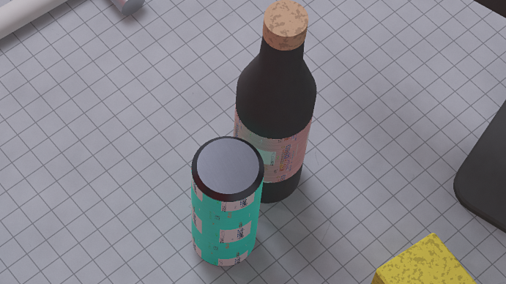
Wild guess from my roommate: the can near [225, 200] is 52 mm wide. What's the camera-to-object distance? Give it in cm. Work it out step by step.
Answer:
Actual size ≈ 5.1 cm
Edge pixels: (191, 201), (260, 201)
Size in the image = 260 - 191 = 69 px
Focal length ≈ 1070 px
Depth = focal length · actual size / size in the image = 1070 · 5.1 / 69 = 79.1 cm
